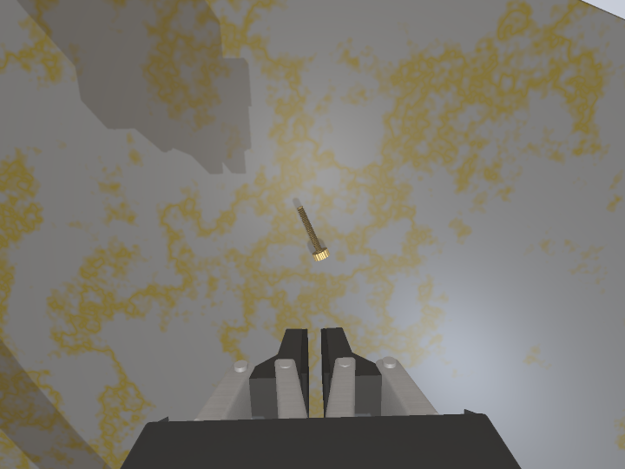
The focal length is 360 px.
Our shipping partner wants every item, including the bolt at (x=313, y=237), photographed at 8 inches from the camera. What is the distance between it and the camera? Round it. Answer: about 10 inches
